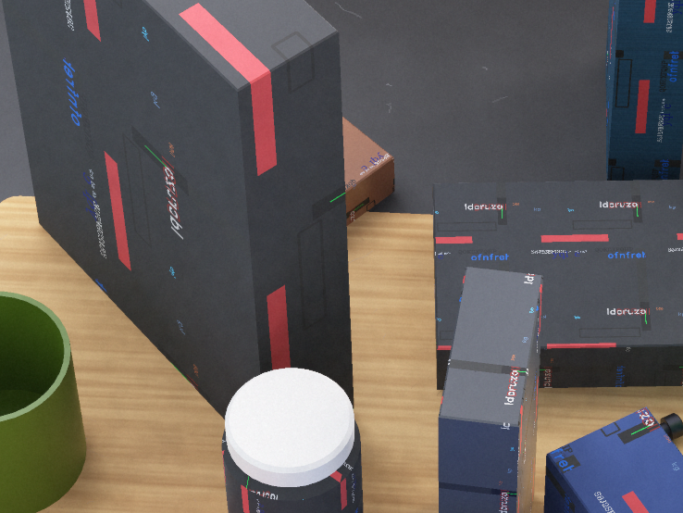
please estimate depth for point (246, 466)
135 cm
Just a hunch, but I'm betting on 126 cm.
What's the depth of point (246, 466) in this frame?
135 cm
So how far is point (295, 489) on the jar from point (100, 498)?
17 cm
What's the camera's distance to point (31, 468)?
145 cm
